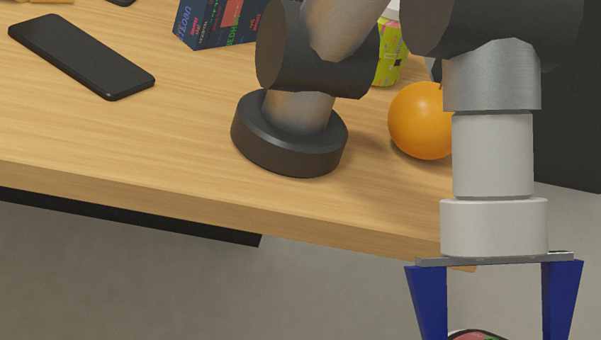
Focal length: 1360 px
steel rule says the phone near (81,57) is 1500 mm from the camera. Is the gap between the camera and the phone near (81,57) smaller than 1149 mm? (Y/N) N.
